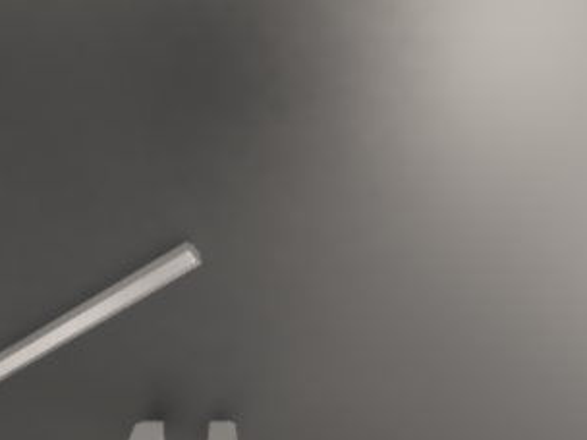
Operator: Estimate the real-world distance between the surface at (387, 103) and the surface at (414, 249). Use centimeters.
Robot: 2.1 cm
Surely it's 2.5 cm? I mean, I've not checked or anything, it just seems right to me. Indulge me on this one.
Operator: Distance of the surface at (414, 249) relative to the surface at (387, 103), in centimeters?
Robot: 2.1 cm
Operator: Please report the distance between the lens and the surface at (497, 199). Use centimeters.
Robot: 8.4 cm
